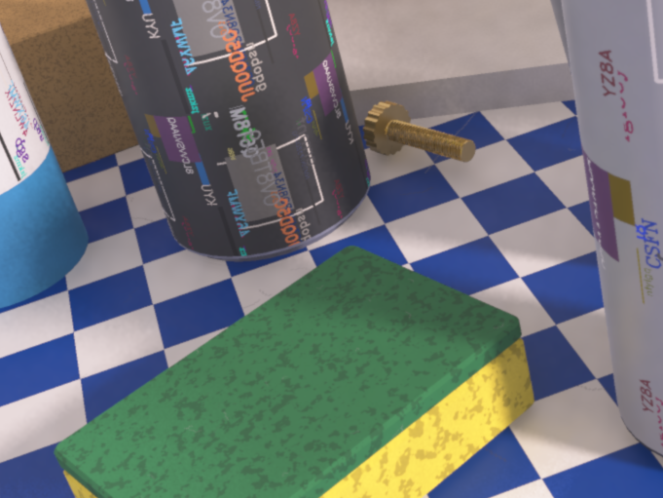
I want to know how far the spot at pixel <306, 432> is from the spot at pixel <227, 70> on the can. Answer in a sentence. A straight line from the spot at pixel <227, 70> on the can to the spot at pixel <306, 432> would be 131 mm long.
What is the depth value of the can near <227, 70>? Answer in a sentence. The depth of the can near <227, 70> is 377 mm.
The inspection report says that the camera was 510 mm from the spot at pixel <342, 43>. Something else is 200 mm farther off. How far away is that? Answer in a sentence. That would be 710 mm.
